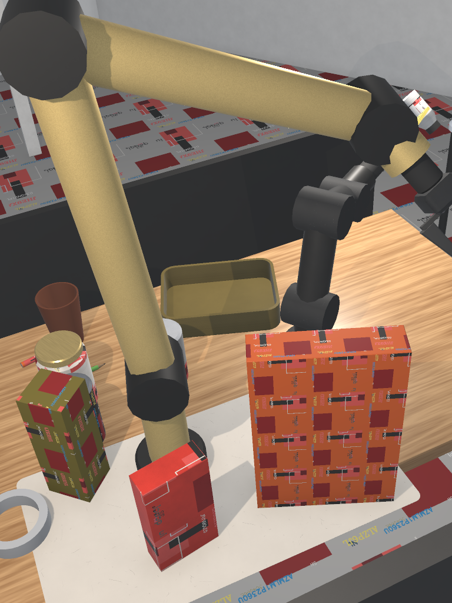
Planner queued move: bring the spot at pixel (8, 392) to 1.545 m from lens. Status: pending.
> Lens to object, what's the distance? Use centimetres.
Estimated at 127.8 cm.
